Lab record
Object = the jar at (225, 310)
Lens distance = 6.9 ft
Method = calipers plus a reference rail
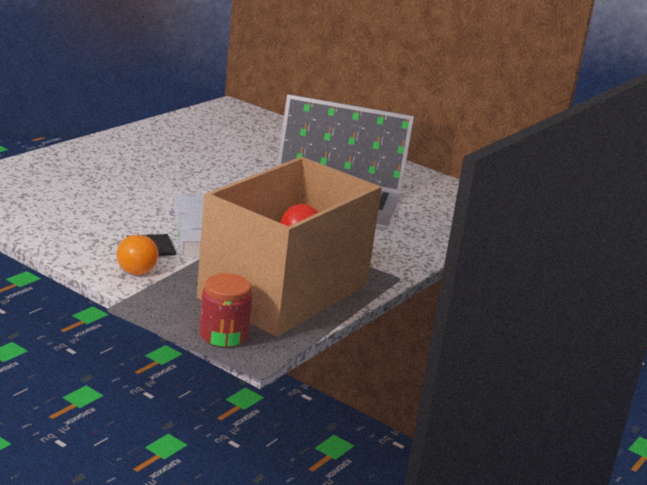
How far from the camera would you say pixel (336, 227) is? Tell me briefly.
The camera is 7.4 ft from pixel (336, 227).
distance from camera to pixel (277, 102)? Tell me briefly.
The camera is 11.2 ft from pixel (277, 102).
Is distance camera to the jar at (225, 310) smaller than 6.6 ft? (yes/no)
No.
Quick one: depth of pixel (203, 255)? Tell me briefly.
The camera is 7.4 ft from pixel (203, 255).
